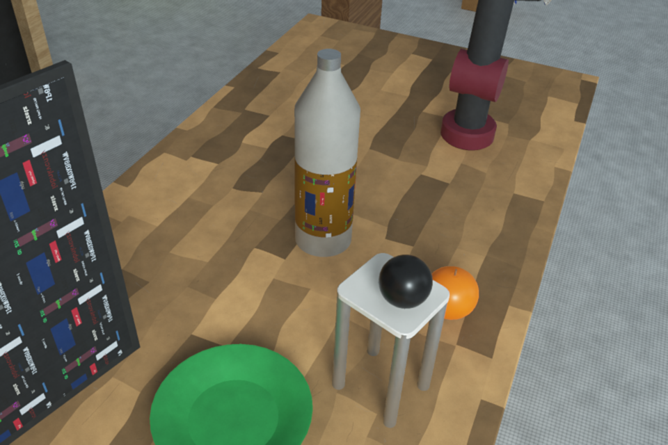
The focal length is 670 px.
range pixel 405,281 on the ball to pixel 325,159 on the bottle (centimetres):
28
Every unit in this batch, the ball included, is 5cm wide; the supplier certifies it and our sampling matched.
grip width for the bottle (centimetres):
8
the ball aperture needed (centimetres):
5
